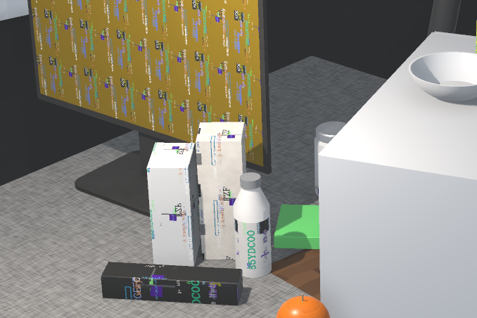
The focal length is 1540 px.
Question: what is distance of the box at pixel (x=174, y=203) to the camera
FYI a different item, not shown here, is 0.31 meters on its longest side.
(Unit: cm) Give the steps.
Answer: True size ≈ 18.2 cm
Edge pixels: (170, 143), (177, 264)
Size in pixels = √((177 − 170)² + (264 − 143)²) = 121 px
Depth = focal length × true size ÷ size in pixels = 1540 × 18.2 ÷ 121 = 231.6 cm
